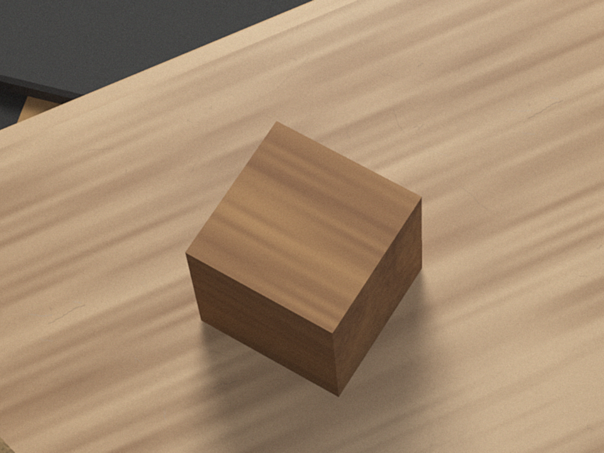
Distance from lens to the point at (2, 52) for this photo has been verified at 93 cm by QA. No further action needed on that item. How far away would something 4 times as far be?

That would be 372 cm.

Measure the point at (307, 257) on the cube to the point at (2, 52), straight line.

44.9 cm

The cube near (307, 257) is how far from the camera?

It's 50.8 cm away.

